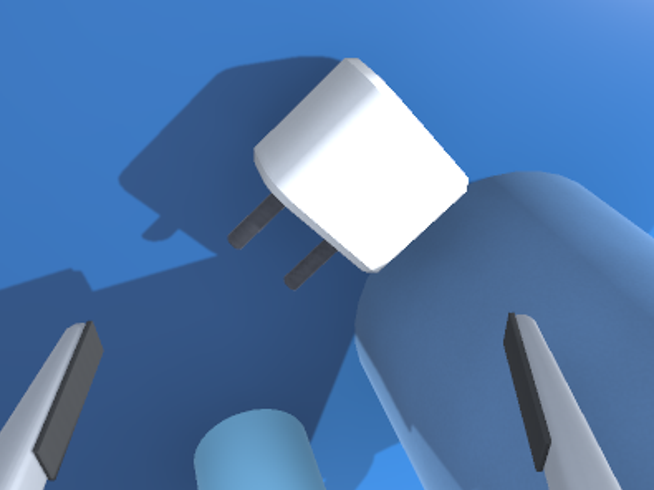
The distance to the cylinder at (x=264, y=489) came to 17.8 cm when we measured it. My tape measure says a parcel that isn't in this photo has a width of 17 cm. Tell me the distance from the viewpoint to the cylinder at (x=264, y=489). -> 17.8 cm
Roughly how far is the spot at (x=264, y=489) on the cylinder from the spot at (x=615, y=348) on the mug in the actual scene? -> 10.1 cm
